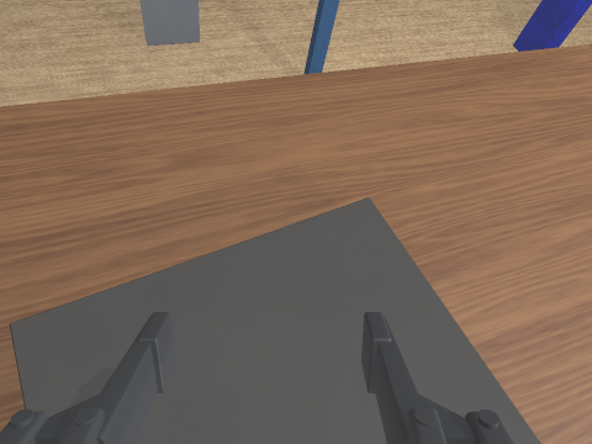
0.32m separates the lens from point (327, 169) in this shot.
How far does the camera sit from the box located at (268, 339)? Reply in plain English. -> The distance between the lens and the box located at (268, 339) is 0.21m.
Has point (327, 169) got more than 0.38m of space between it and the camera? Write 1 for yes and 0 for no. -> 0
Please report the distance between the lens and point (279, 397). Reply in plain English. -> The distance between the lens and point (279, 397) is 0.2m.
